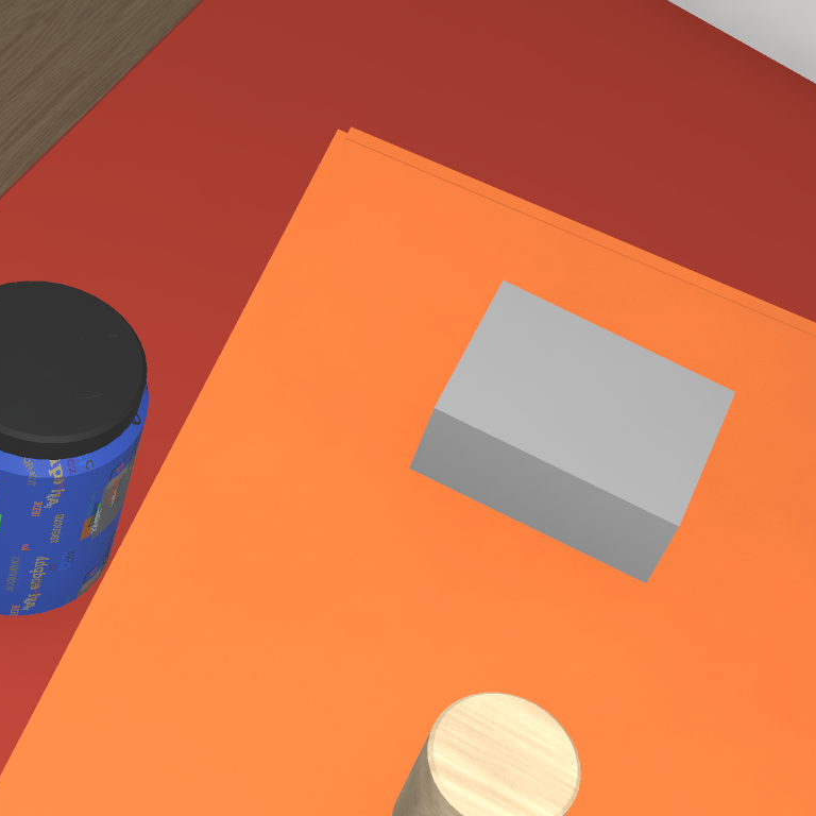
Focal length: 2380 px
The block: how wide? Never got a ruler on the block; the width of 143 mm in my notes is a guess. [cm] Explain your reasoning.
Depth ≈ 68.3 cm
Edge pixels: (453, 372), (694, 489)
Apparent span = √((694 − 453)² + (489 − 372)²) = 268 px
Physical span = depth × apparent span / focal length = 68.3 × 268 / 2380 = 7.7 cm
